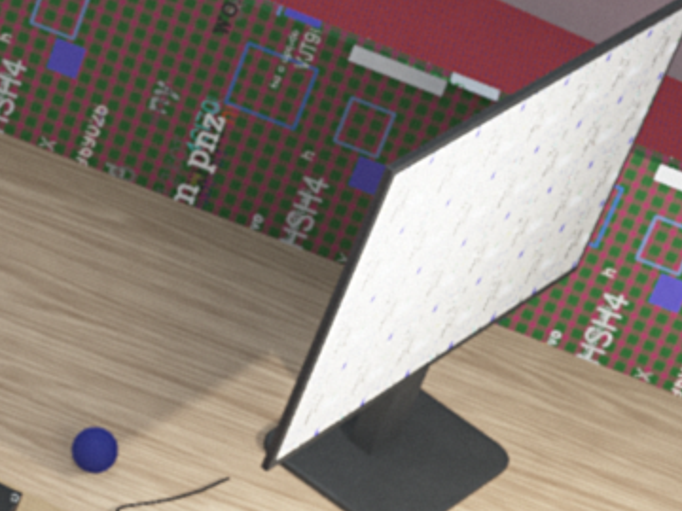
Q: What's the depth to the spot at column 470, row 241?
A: 3.98 metres
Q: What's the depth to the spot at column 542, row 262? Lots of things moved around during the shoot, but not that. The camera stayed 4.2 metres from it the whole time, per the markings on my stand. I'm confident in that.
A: 4.2 metres
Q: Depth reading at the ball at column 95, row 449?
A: 3.96 metres
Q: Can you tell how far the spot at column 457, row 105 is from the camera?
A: 4.27 metres
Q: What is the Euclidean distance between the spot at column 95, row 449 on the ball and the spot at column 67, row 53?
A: 0.52 metres
